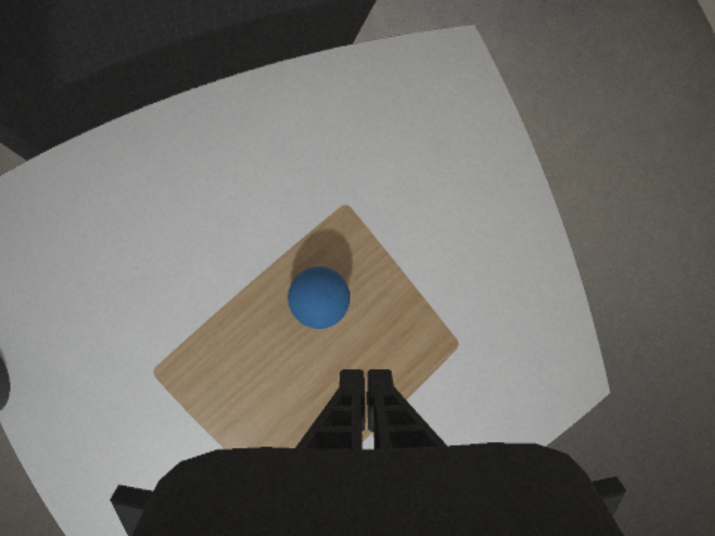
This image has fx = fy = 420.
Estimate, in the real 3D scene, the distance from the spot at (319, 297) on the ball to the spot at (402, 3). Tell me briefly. ~65.7in
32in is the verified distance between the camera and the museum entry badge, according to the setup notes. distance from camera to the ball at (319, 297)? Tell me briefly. Close to 16.4in.
